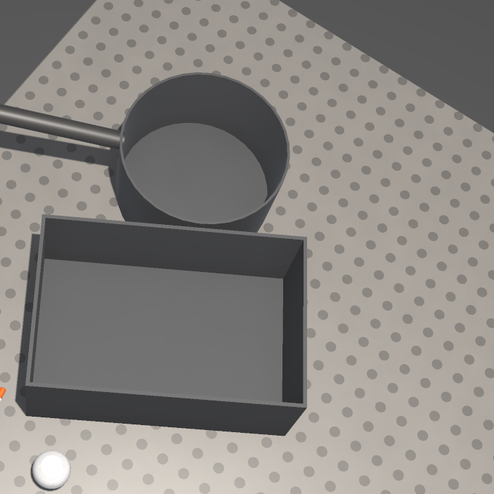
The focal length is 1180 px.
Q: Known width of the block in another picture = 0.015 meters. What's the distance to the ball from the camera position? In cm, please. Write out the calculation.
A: Actual span ≈ 4.2 cm
Edge pixels: (32, 469), (70, 469)
Span in the image = 70 - 32 = 38 px
Distance = focal length * actual span / span in the image = 1180 * 4.2 / 38 = 130.4 cm
